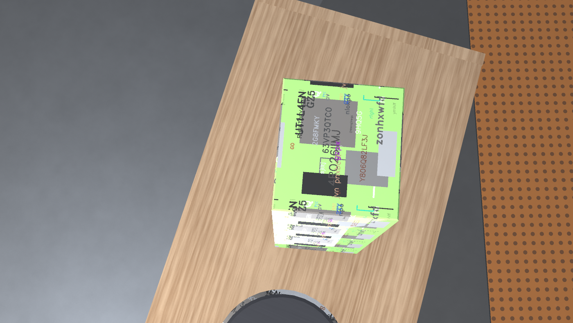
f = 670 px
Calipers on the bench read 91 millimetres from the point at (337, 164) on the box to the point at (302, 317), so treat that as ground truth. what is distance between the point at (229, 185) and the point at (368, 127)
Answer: 186 millimetres
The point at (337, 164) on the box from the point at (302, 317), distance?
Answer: 91 millimetres
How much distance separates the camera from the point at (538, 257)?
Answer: 1518 millimetres
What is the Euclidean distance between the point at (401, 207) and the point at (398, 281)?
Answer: 51 millimetres
